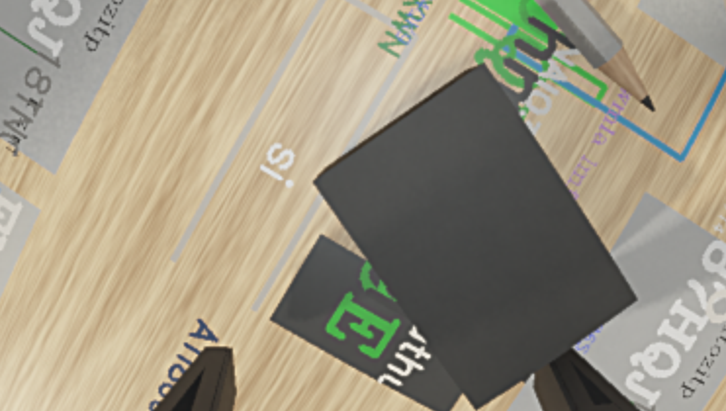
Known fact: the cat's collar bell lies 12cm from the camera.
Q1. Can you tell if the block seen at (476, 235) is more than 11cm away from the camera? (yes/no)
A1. Yes.

